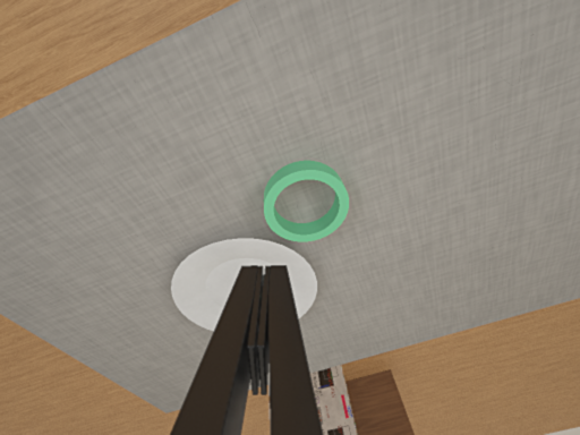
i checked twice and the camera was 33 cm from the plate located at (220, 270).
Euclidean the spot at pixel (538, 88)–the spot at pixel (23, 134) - 42.6 cm
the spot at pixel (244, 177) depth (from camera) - 26.9 cm
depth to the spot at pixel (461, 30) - 21.4 cm
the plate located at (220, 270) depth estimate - 33 cm
